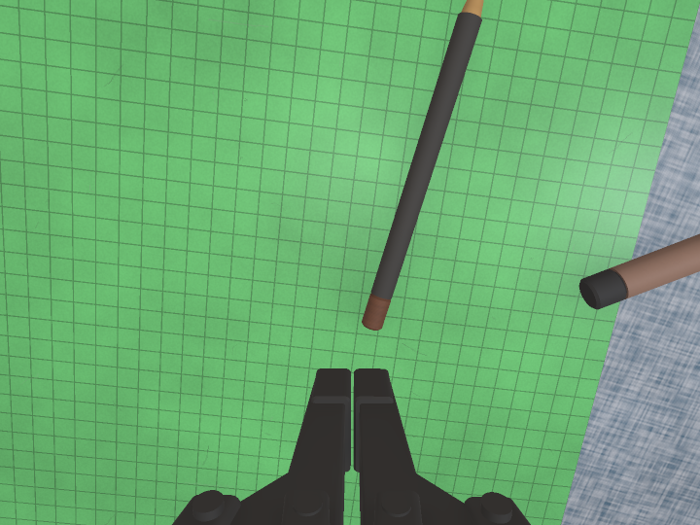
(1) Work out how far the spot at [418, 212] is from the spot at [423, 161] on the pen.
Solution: roughly 1.8 cm
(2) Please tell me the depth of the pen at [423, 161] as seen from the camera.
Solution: roughly 15.6 cm
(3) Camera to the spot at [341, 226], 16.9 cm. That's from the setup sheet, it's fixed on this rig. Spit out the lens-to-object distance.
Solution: 16.9 cm
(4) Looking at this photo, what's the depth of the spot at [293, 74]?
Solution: roughly 15.7 cm
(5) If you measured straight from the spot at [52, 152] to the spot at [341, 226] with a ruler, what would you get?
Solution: roughly 11.2 cm
